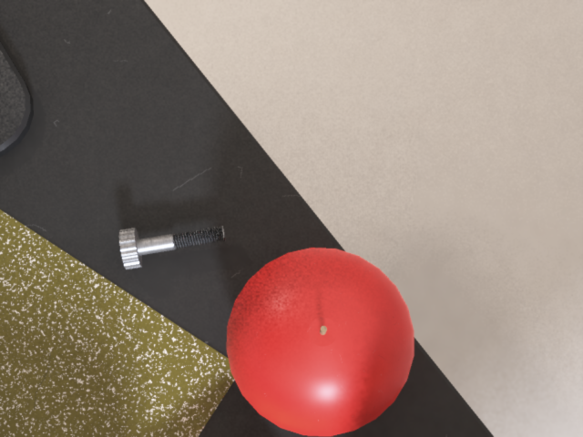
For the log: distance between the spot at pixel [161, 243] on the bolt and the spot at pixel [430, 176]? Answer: roughly 0.942 m
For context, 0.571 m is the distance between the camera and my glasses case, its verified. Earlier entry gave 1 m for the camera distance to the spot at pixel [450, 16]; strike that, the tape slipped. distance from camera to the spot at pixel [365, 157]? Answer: roughly 1.372 m
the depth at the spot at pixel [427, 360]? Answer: roughly 0.464 m
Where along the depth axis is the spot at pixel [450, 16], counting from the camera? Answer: roughly 1.419 m
